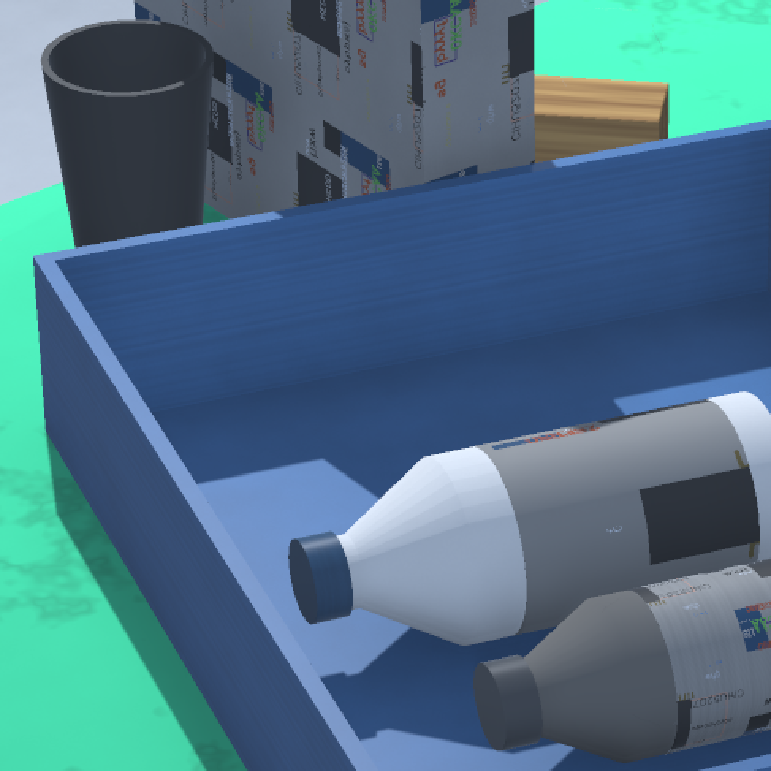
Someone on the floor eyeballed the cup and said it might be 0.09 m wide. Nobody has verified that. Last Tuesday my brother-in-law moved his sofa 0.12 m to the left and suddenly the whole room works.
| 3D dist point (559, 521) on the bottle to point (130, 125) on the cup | 0.29 m |
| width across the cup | 0.06 m |
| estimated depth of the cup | 1.77 m |
